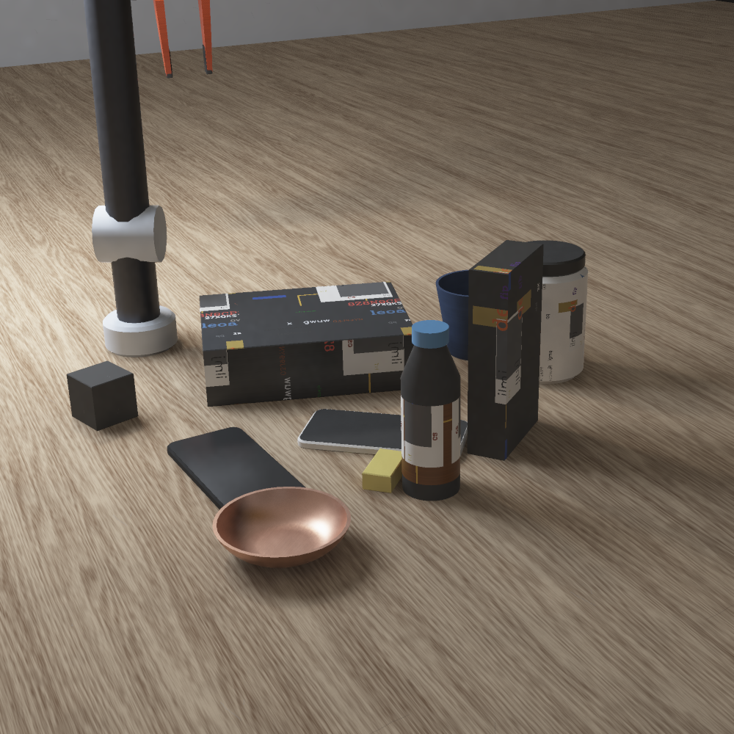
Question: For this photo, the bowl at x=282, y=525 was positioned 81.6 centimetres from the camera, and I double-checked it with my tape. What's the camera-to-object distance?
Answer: 81.6 centimetres from the camera.

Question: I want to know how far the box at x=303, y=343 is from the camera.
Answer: 99.3 centimetres from the camera.

